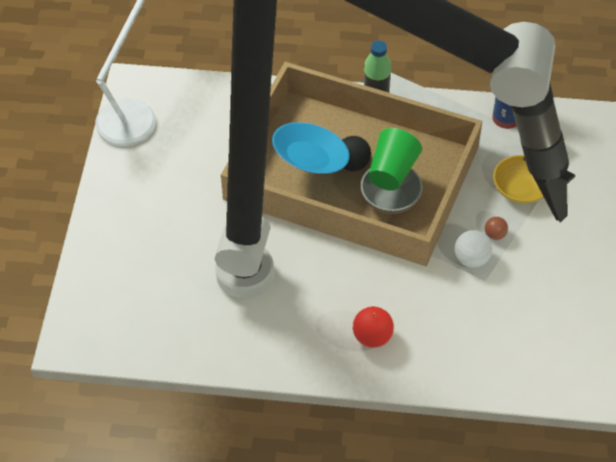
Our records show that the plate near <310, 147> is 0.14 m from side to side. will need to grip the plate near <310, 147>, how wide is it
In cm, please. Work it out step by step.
True span = 14.0 cm (as stated)
There's nothing to calculate: the width is 14.0 cm.
